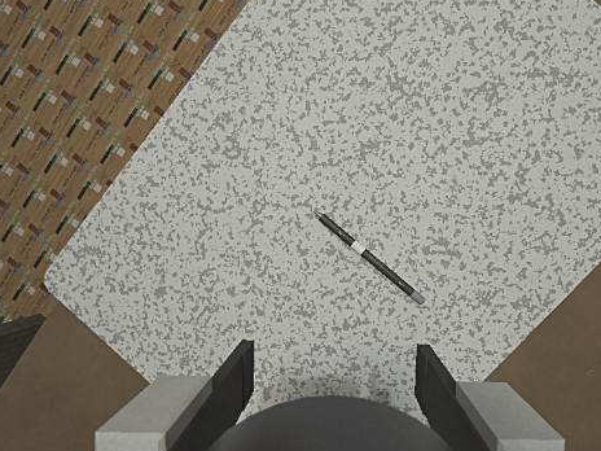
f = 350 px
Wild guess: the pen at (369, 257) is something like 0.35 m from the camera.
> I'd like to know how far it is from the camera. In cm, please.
28.3
